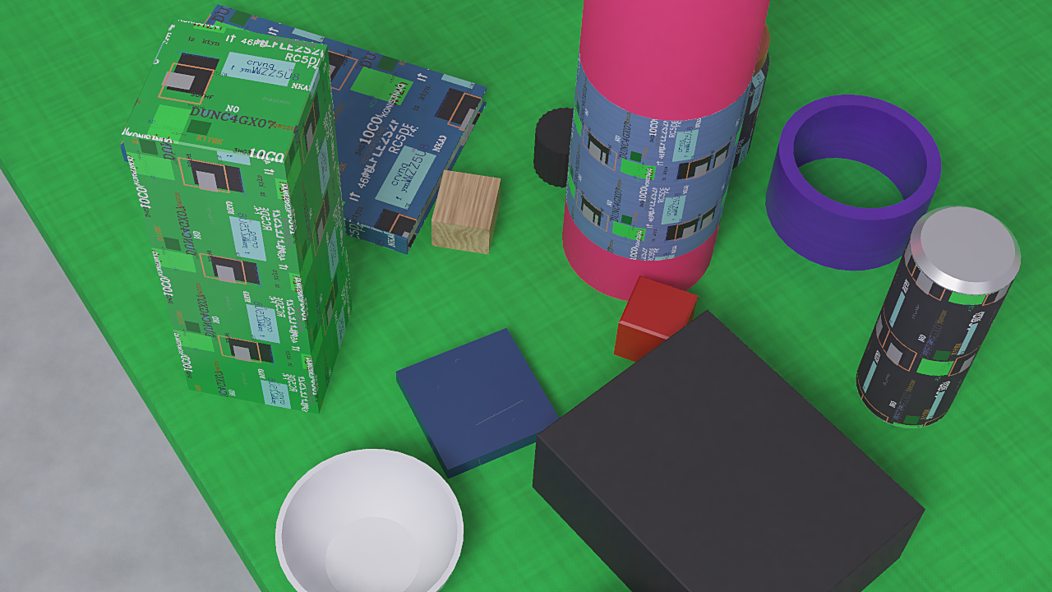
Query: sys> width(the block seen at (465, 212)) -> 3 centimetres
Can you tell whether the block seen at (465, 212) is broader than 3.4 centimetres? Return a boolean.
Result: False
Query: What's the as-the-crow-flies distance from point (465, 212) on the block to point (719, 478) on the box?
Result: Approximately 19.1 centimetres.
